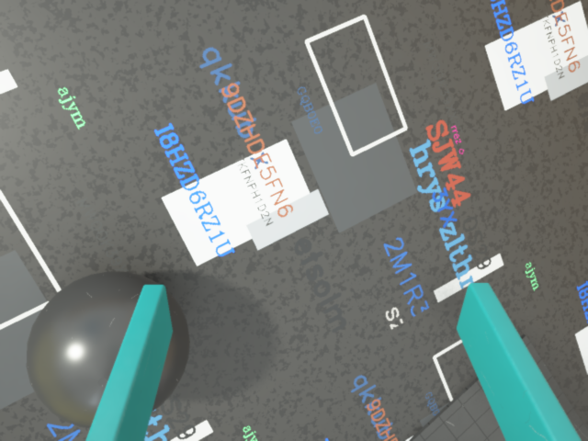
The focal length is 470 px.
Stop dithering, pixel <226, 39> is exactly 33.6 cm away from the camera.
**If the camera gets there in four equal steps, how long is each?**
It works out to 8.4 cm.

